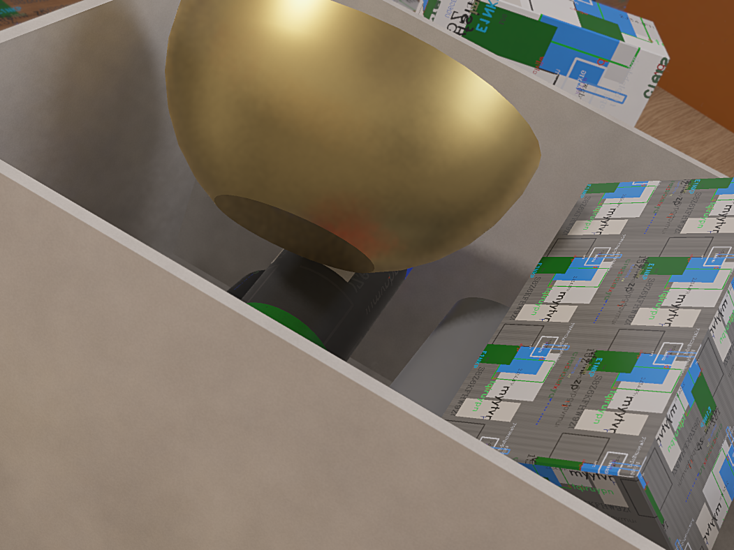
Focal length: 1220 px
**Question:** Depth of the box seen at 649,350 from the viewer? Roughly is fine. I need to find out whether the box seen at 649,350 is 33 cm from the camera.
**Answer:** about 46 cm

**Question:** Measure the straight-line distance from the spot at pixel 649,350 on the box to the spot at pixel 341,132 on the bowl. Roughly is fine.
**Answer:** about 15 cm

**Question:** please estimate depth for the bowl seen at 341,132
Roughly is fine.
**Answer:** about 48 cm

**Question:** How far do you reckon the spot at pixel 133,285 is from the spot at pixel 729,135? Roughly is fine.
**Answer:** about 100 cm

